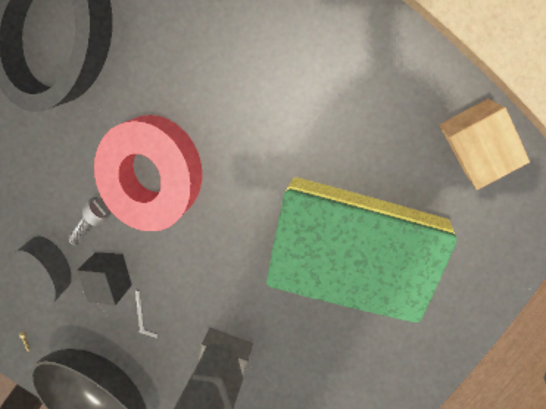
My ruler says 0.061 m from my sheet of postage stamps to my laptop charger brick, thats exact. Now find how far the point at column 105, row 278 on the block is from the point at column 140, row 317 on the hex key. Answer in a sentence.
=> Taking depth into account, the point at column 140, row 317 on the hex key and the point at column 105, row 278 on the block are 0.059 m apart.
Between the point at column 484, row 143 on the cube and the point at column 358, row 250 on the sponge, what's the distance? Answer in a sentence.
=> A string stretched from the point at column 484, row 143 on the cube to the point at column 358, row 250 on the sponge would measure 0.091 m.
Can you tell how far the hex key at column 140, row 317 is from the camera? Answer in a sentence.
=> The hex key at column 140, row 317 has a depth from the camera of 0.312 m.
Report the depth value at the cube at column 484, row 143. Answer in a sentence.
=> The z-distance from the camera to the cube at column 484, row 143 is 0.174 m.
